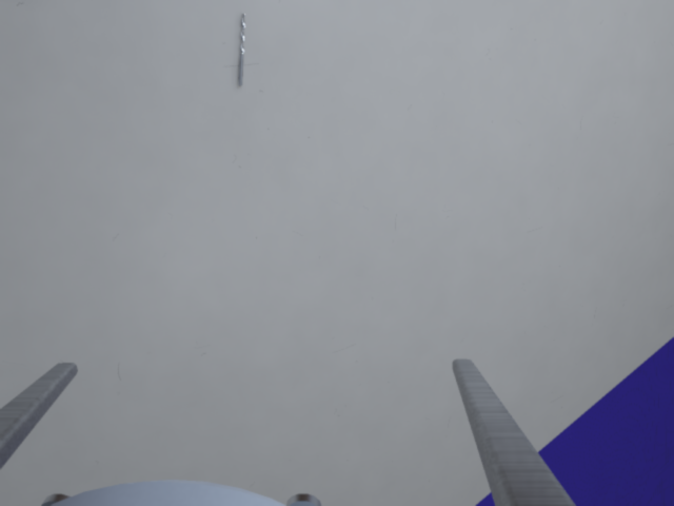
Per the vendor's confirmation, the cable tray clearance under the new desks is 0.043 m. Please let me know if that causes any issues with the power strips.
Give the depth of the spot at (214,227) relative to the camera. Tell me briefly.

Relative to the camera, the spot at (214,227) sits at a depth of 0.419 m.

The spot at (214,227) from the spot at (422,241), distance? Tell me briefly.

Between the spot at (214,227) and the spot at (422,241), the distance is 0.233 m.

